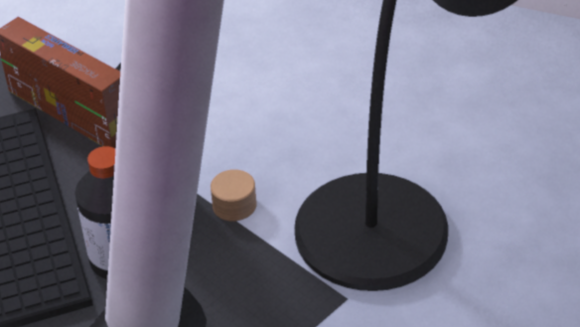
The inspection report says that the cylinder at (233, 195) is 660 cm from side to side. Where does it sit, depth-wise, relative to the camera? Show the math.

660 cm can't be right, so I'll go by the picture.
Actual size ≈ 4.5 cm
Edge pixels: (212, 197), (255, 193)
Size in the image = √((255 - 212)² + (197 - 193)²) = 43 px
Focal length ≈ 1240 px
Depth = focal length × actual size / size in the image = 1240 × 4.5 / 43 = 129.8 cm
